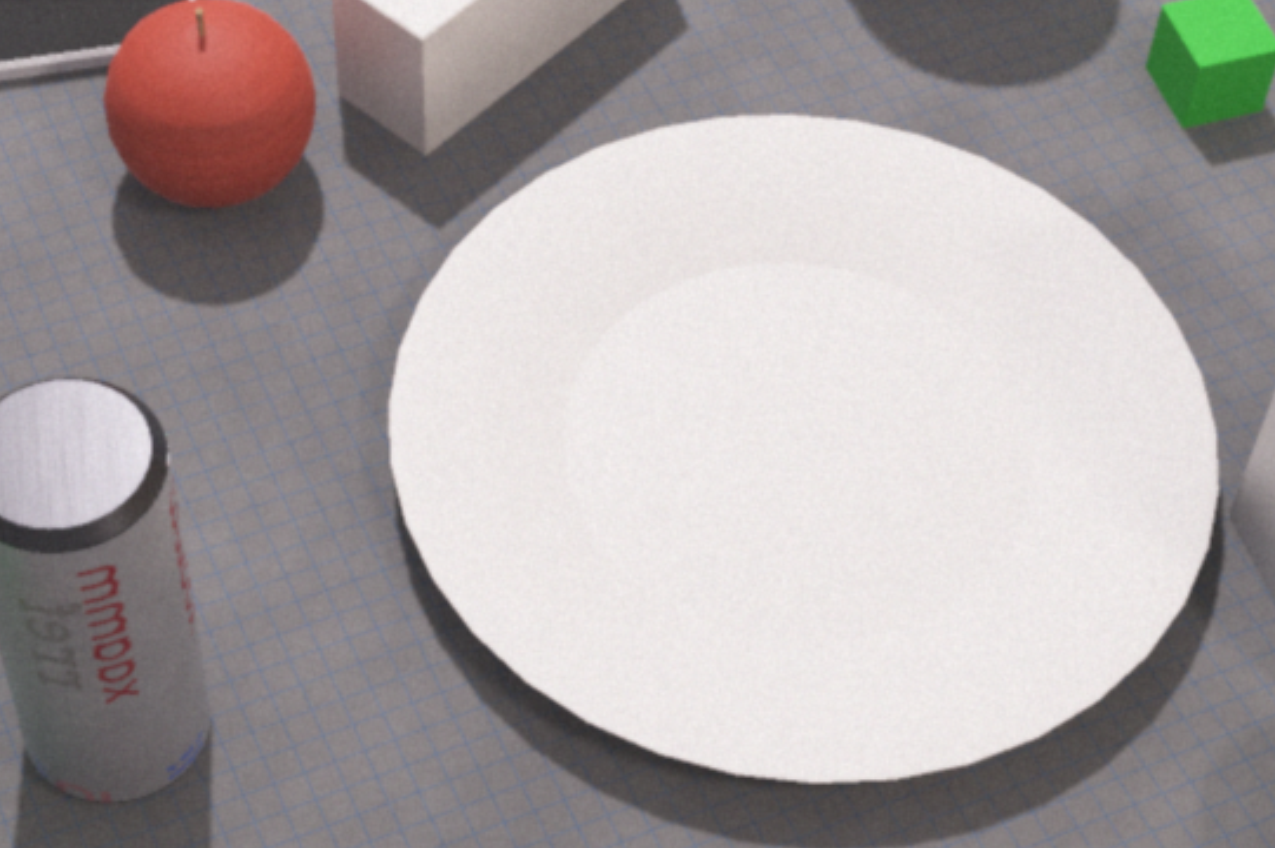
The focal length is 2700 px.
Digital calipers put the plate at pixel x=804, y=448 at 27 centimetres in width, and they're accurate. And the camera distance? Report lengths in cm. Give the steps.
True size = 27.0 cm, as given
Edges: (396, 367), (1210, 530)
Size in pixels = √((1210 − 396)² + (530 − 367)²) = 830 px
Distance from the camera = focal length × true size ÷ size in pixels = 2700 × 27.0 ÷ 830 = 87.8 cm
